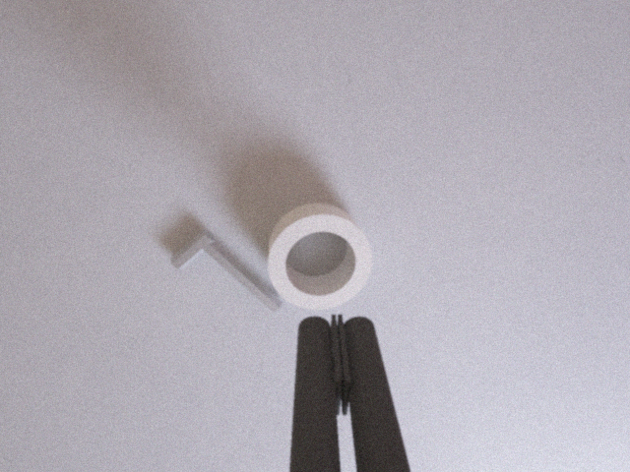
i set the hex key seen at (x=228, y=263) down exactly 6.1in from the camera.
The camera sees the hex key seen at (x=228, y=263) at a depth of 6.1in.
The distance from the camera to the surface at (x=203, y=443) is 8.1in.
